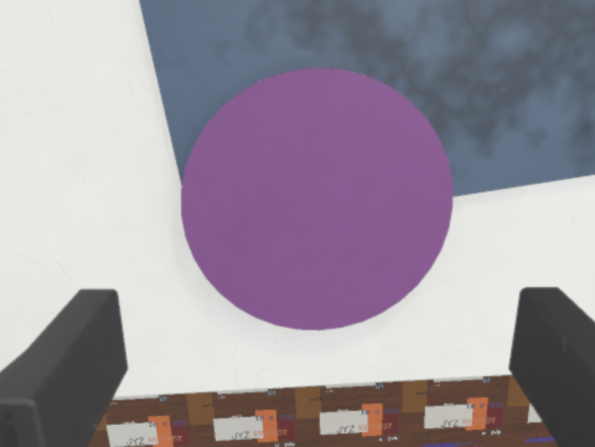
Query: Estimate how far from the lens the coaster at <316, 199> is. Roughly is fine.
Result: The distance between the lens and the coaster at <316, 199> is 19 cm.
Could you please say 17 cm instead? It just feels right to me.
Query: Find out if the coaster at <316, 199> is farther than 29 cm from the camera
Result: No.
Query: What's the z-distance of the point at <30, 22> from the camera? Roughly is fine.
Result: Along the camera's viewing axis, the point at <30, 22> is 18 cm out.
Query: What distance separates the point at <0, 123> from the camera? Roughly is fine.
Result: Measured from the camera, the point at <0, 123> is 19 cm away.
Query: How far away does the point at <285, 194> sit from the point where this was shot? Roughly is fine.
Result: The z-distance from the camera to the point at <285, 194> is 19 cm.
